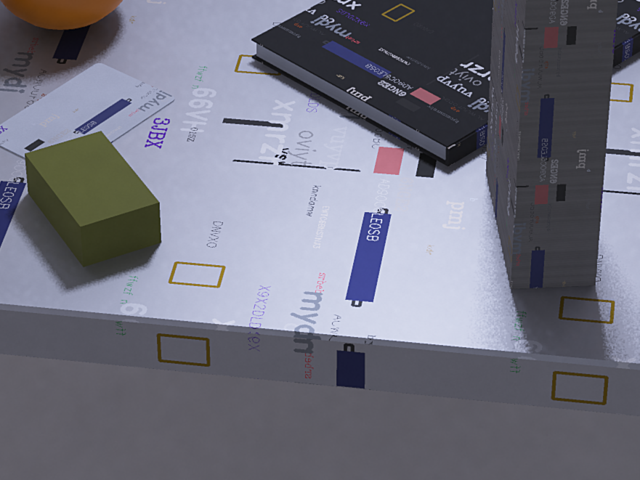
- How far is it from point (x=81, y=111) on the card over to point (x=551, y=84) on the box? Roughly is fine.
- 28 centimetres.
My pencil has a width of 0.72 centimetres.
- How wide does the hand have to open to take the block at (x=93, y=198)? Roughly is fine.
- 5 centimetres.
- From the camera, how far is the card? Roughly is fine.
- 129 centimetres.
